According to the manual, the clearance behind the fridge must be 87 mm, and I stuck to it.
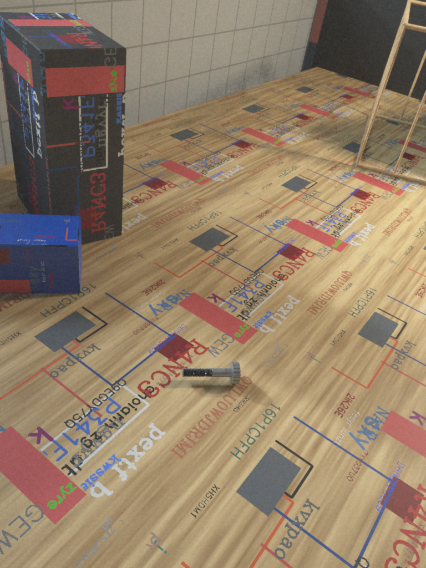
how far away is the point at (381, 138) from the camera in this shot 733 mm
